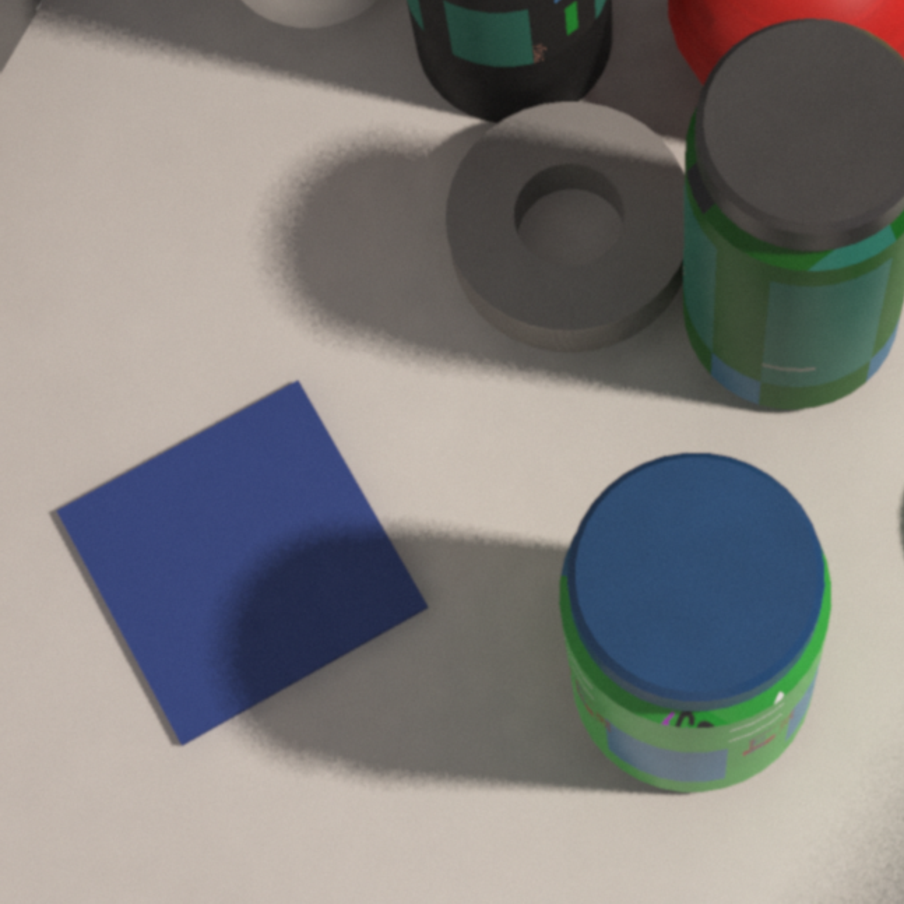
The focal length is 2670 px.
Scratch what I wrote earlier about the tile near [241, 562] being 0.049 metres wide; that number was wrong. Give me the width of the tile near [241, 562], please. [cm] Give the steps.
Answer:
Distance from the camera ~ 75.4 cm
Edges: (119, 628), (361, 492)
Size in pixels = sqrt((361 - 119)**2 + (628 - 492)**2) = 278 px
Actual size = distance from the camera * size in pixels / focal length = 75.4 * 278 / 2670 = 7.9 cm
